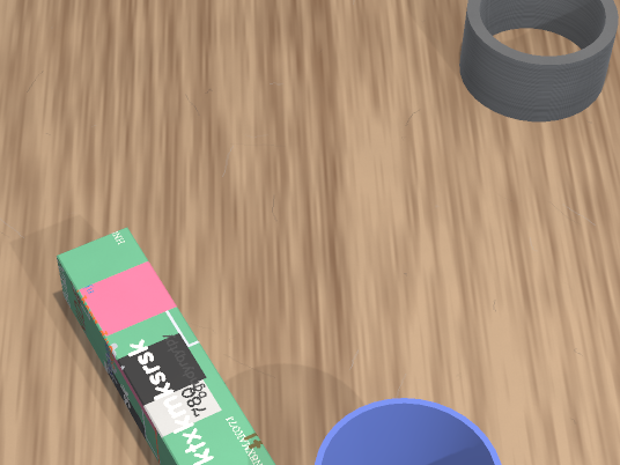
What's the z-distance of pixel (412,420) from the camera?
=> 721 mm
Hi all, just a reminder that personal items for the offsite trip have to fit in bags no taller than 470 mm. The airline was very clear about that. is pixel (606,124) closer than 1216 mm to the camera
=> Yes
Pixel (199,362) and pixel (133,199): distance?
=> 155 mm
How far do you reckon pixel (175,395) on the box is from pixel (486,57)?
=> 300 mm
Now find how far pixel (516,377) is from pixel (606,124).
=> 201 mm
